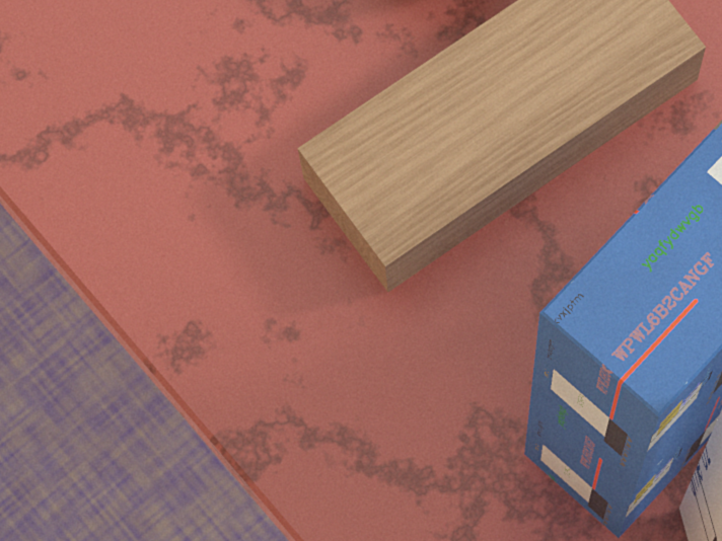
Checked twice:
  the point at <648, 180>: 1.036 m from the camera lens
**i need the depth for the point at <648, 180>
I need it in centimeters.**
103.6cm

